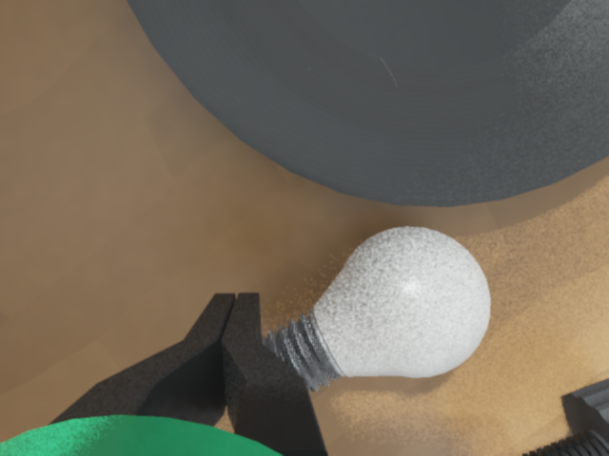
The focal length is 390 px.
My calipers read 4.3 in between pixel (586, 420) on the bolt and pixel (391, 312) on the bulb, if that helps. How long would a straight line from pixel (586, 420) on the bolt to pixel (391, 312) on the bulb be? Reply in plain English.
Straight line: 4.3 in.
